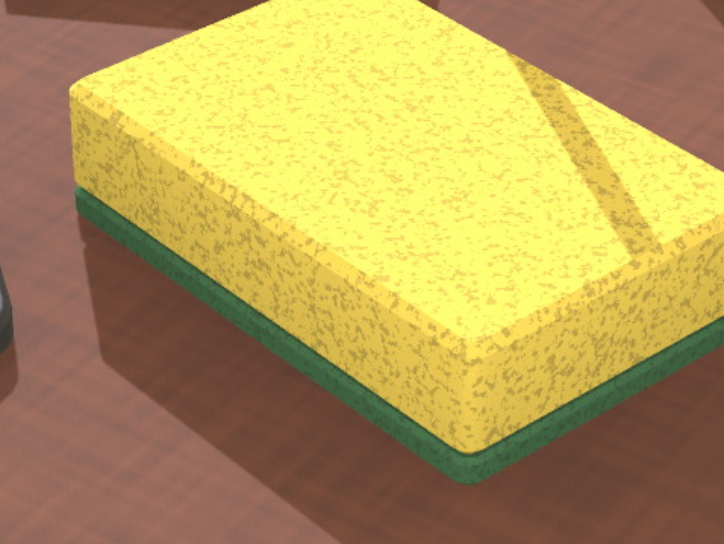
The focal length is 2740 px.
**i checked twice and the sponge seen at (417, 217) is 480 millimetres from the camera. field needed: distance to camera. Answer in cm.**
48 cm

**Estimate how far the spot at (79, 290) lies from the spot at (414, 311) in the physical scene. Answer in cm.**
8.2 cm

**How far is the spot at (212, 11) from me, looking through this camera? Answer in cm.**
59.8 cm

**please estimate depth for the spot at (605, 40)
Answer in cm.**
59 cm

